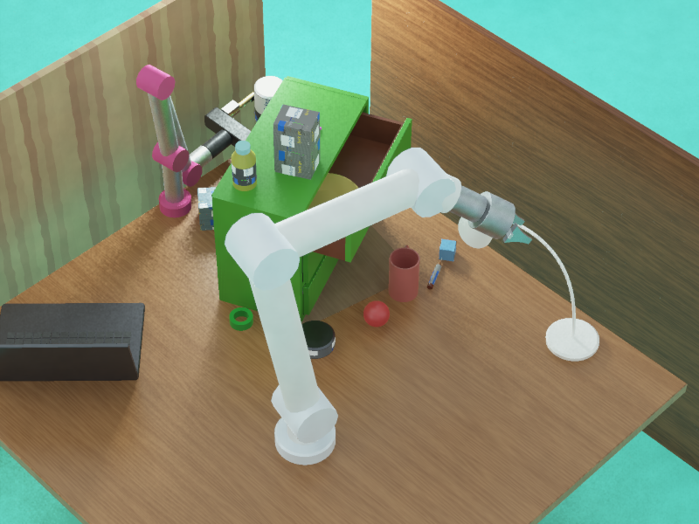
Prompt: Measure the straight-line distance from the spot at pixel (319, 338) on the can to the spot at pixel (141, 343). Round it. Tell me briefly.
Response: About 0.4 metres.

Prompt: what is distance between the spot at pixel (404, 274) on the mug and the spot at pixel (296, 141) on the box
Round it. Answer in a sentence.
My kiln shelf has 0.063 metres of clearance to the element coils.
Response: It's about 0.4 metres.

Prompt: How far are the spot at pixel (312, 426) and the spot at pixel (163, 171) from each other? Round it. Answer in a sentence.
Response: It's about 0.8 metres.

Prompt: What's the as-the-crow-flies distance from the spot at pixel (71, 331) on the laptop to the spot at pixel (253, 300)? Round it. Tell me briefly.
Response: Estimated: 0.4 metres.

